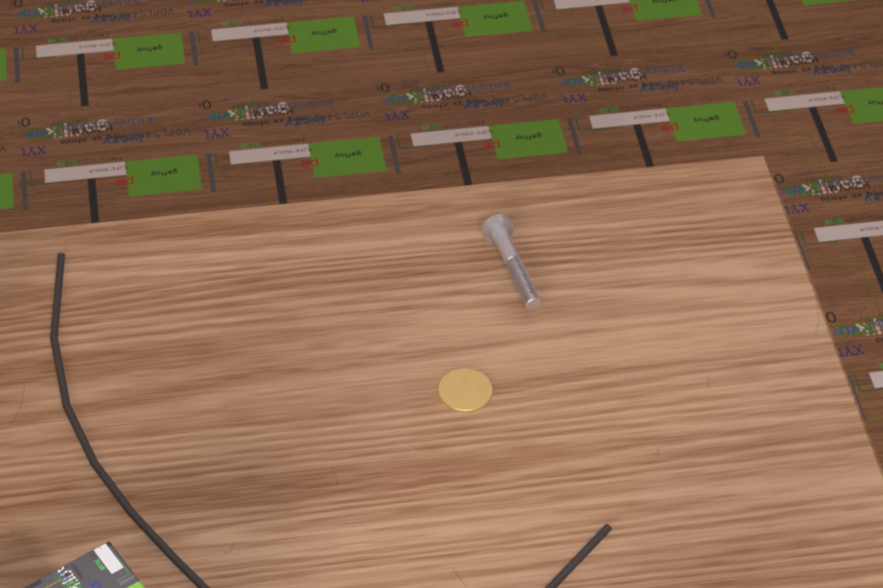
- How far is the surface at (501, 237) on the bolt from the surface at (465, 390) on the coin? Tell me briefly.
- roughly 9.1cm
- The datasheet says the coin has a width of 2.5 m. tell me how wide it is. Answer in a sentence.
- About 2.5cm, going by the photo. Is 2.5 m a typo?
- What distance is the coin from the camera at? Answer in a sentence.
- The coin sits about 101.6cm away.
